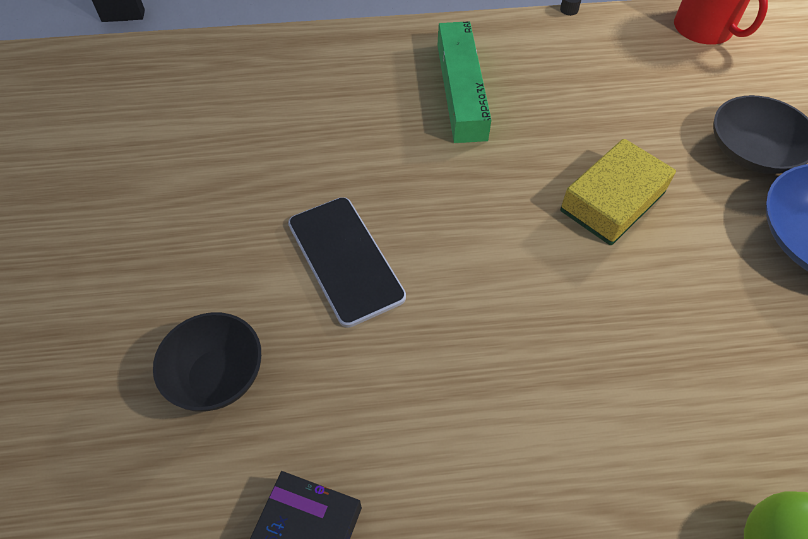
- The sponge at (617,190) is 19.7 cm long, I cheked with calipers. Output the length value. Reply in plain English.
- 19.7 cm, as you mentioned.
